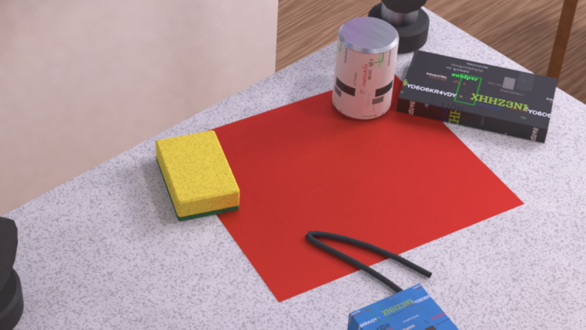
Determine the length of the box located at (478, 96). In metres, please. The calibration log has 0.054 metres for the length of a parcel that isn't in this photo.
0.19 metres
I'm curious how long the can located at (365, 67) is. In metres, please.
0.13 metres
